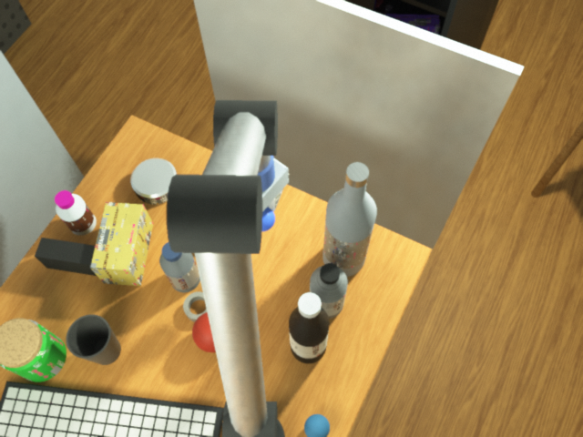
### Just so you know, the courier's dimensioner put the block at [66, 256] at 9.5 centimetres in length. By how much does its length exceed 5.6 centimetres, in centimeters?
3.9

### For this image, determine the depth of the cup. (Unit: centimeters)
98.9

